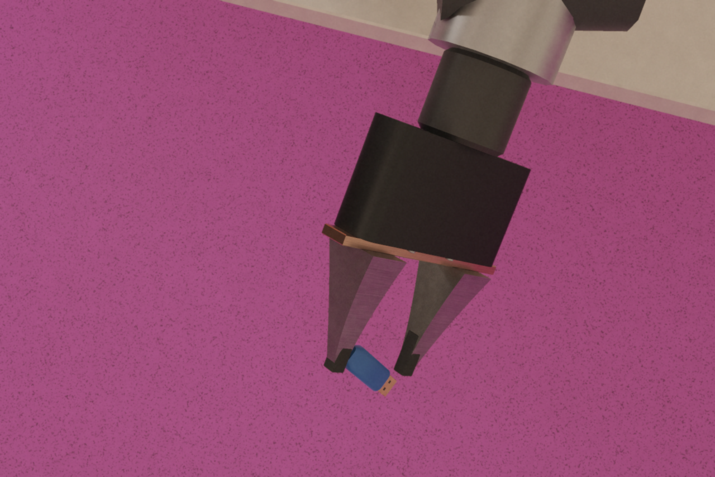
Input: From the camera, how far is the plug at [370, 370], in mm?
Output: 497 millimetres.
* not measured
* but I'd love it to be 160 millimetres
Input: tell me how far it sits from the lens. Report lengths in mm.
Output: 497 millimetres.
